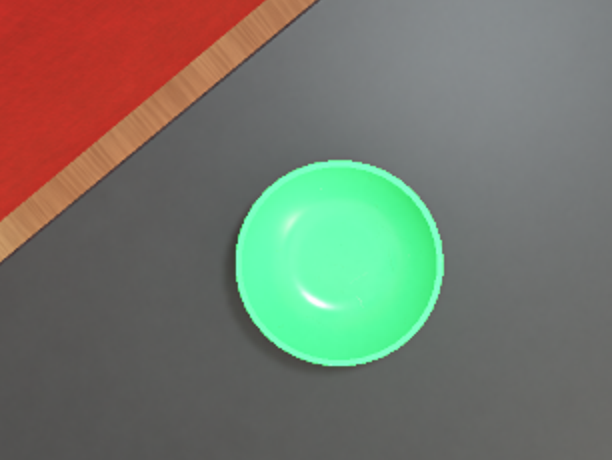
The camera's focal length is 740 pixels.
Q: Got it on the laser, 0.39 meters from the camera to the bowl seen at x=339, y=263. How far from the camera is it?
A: 0.39 meters
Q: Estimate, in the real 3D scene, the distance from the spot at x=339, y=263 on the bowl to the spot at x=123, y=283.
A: 0.116 meters
